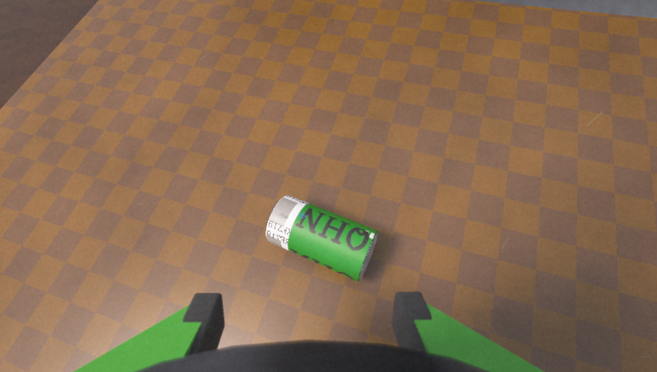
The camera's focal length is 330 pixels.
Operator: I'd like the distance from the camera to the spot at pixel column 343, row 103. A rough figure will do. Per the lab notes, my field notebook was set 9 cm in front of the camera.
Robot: Around 22 cm.
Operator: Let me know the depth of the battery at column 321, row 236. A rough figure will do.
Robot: Around 15 cm.
